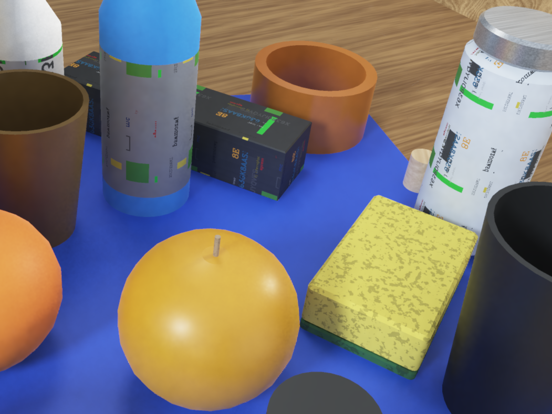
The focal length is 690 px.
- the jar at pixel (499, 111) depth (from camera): 38 cm
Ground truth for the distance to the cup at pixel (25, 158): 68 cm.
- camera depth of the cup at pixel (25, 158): 68 cm
